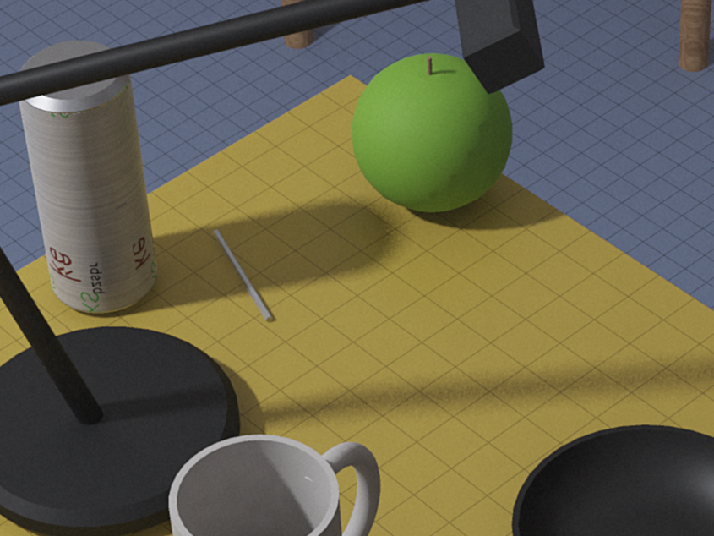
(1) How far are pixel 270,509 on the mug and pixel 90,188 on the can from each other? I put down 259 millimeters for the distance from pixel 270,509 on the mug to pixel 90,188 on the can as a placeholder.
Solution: 204 millimeters
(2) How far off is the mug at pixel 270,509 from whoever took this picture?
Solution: 1047 millimeters
